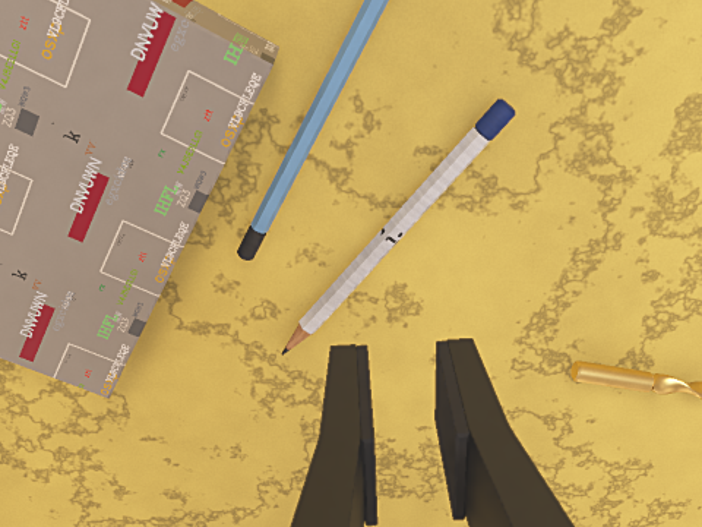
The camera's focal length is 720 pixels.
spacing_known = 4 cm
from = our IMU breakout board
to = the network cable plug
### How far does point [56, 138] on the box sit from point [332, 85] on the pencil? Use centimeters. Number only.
9.1

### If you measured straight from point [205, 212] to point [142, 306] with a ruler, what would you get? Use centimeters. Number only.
4.2

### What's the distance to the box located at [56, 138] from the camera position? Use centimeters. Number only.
23.4

